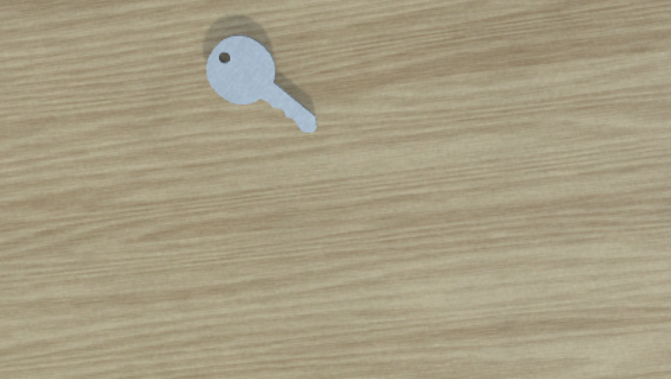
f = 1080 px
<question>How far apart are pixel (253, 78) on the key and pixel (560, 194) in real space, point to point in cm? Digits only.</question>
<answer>11.5</answer>
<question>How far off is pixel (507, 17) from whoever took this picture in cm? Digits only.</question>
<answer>36.4</answer>
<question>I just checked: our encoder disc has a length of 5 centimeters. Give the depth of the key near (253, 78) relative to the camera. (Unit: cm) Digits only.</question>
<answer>37.3</answer>
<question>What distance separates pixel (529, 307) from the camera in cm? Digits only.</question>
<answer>39.6</answer>
